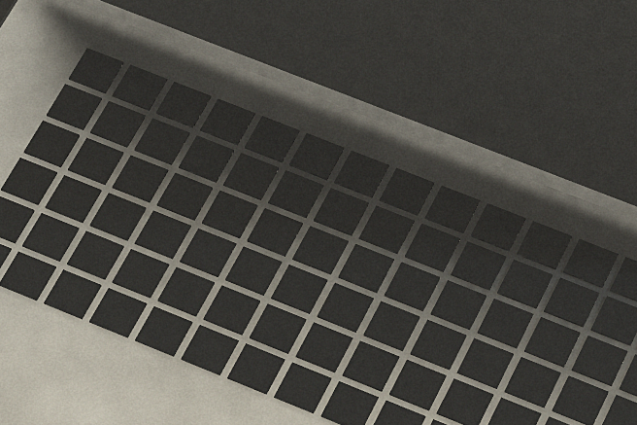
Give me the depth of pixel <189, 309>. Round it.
122 cm.

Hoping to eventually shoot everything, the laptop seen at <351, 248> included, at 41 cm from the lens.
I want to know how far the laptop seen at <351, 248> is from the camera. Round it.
About 123 cm.

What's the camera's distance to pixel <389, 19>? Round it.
The depth is 122 cm.

